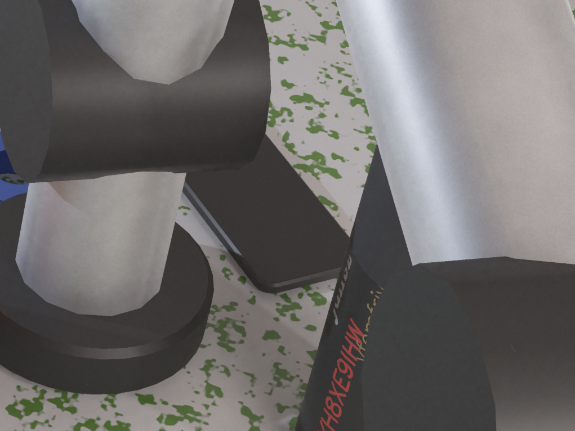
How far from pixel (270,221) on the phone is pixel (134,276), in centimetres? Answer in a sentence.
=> I get 16.2 centimeters.
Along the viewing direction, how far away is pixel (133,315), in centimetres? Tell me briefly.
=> Estimated at 143.4 centimeters.
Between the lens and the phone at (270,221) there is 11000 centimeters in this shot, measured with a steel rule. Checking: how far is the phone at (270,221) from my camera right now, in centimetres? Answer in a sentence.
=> 11000 centimeters can't be right. It looks like about 156.1 centimeters.
